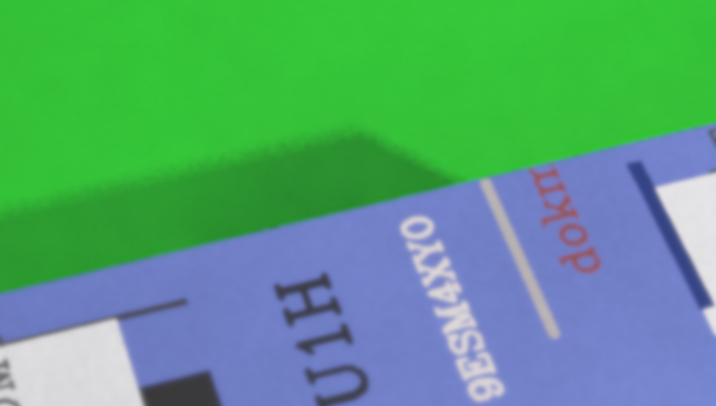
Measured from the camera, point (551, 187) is 19 centimetres away.
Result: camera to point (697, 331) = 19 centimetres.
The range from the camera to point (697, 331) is 19 centimetres.
